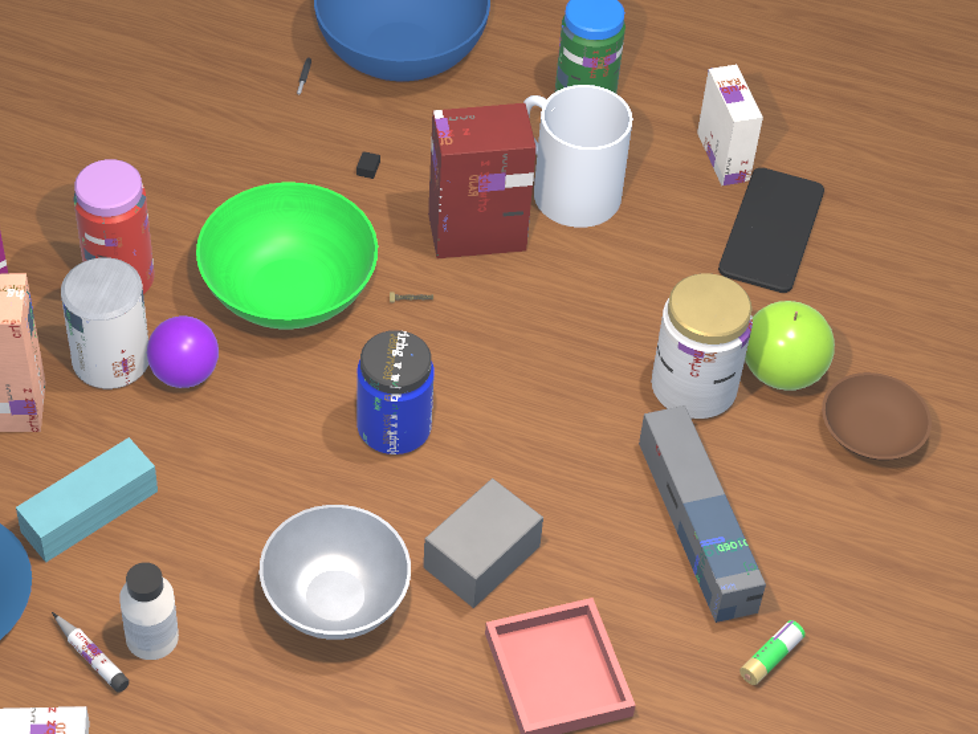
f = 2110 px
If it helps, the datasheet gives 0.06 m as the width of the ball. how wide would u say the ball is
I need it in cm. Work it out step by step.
Real size ≈ 6.0 cm (given)
Answer: 6.0 cm
